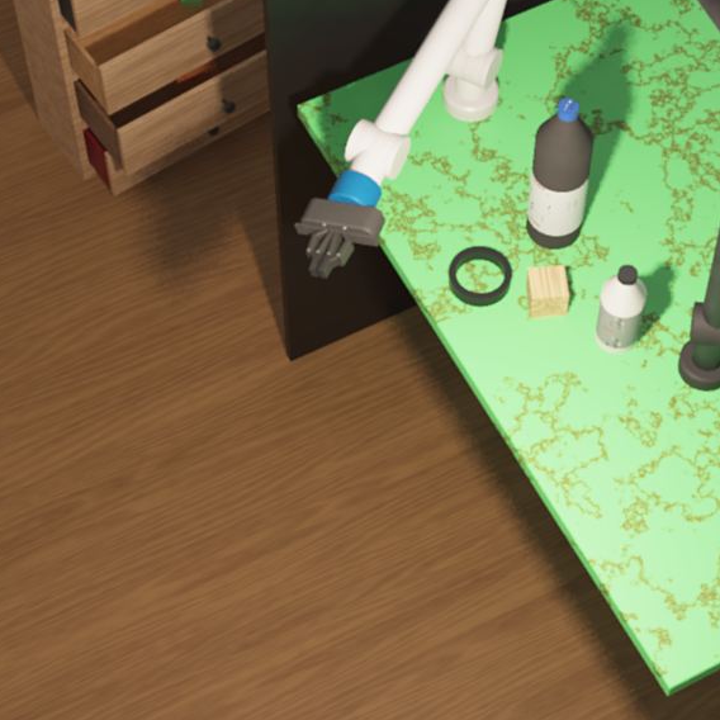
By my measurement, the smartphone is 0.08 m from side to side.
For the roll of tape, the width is 0.1 m.
